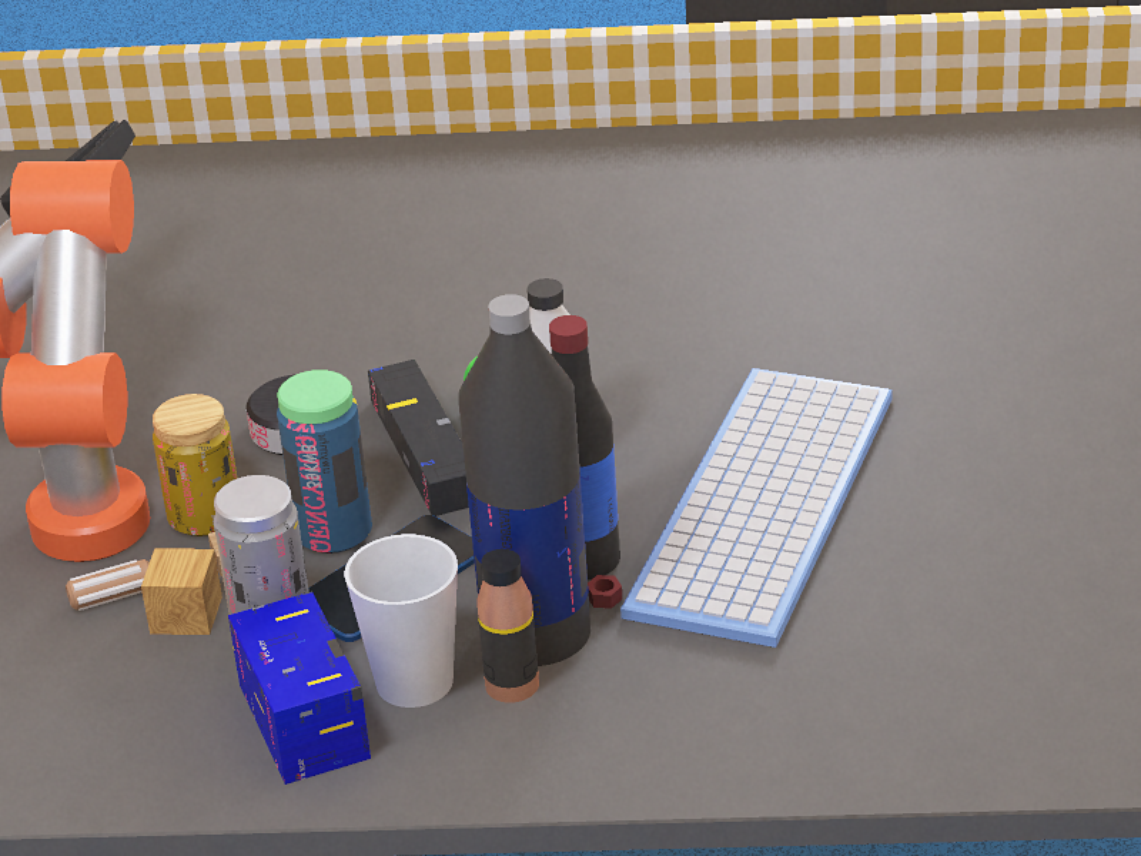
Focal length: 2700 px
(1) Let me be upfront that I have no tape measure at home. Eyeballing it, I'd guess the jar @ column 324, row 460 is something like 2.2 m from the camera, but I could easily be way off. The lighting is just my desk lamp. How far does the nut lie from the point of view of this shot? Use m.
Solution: 2.21
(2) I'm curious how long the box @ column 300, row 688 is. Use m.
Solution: 0.14
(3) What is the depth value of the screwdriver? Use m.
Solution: 2.22
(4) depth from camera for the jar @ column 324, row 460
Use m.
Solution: 2.21
